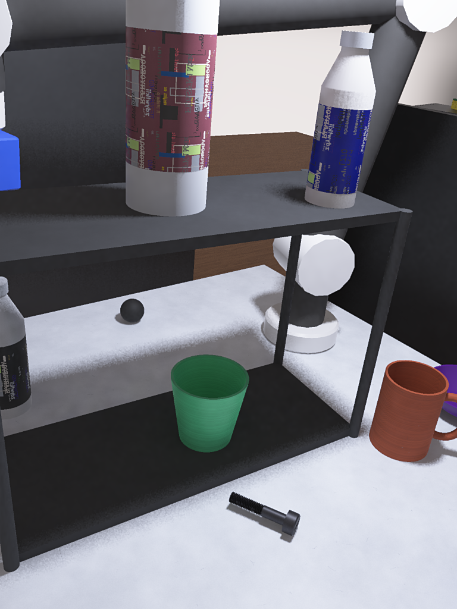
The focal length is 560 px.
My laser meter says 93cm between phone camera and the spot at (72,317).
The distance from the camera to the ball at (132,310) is 91cm.
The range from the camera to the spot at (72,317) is 93cm.
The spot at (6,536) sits 49cm from the camera.
